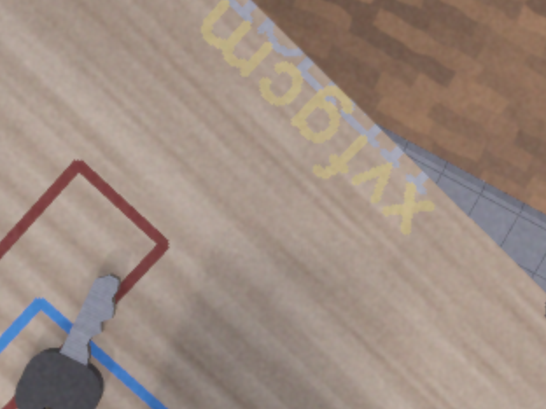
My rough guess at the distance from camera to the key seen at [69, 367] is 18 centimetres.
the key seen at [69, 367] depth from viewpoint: 23 centimetres.
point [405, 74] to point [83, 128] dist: 66 centimetres.
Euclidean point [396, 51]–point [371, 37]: 3 centimetres.
